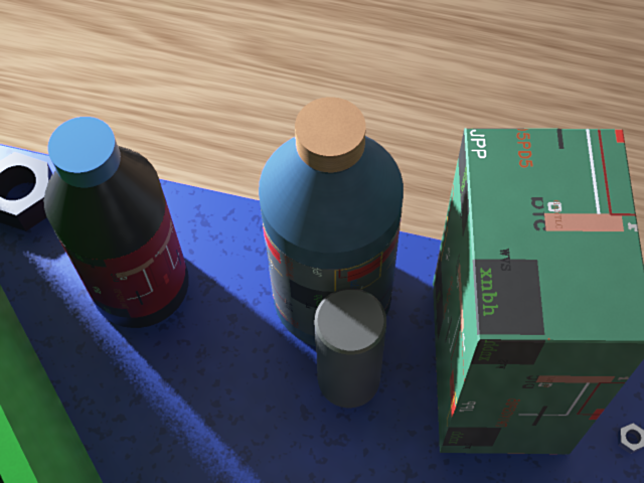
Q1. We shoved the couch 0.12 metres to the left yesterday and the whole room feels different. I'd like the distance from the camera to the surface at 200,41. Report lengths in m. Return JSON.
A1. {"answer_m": 1.434}

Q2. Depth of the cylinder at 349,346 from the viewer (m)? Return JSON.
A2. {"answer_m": 0.455}

